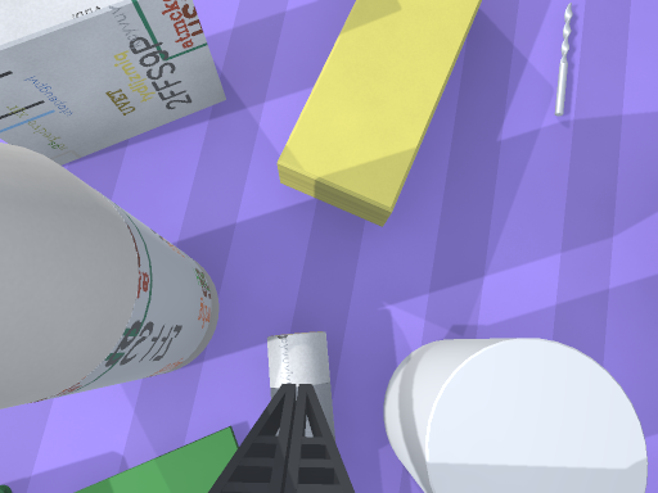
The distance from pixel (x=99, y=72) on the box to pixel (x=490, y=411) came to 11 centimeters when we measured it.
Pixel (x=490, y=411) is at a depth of 9 centimeters.
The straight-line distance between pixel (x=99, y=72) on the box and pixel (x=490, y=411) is 11 centimeters.
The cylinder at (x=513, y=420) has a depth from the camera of 9 centimeters.
